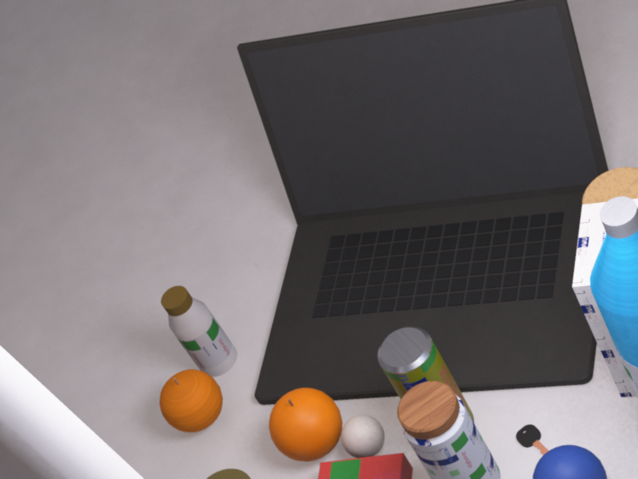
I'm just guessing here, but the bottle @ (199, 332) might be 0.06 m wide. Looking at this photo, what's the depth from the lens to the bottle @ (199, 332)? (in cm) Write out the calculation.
True size ≈ 4.4 cm
Edges: (180, 342), (214, 318)
Size in pixels = √((214 - 180)² + (342 - 318)²) = 42 px
Focal length ≈ 1750 px
Depth = focal length × true size / size in pixels = 1750 × 4.4 / 42 = 183.3 cm
